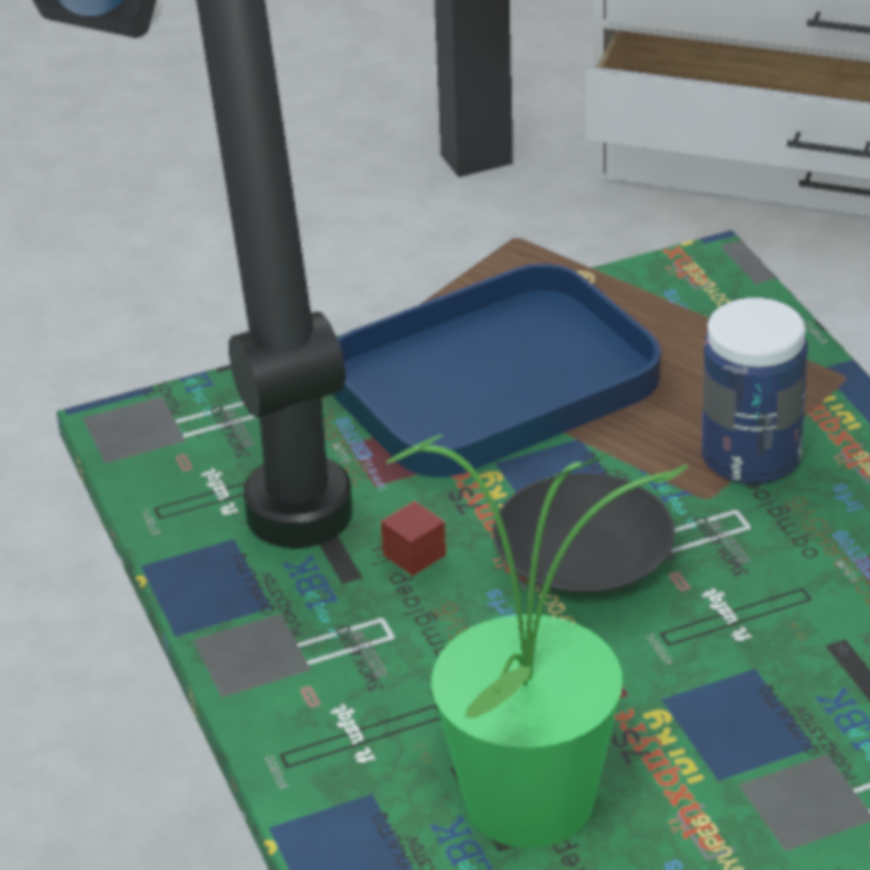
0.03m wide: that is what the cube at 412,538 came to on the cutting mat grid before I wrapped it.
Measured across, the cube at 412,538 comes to 0.03m.
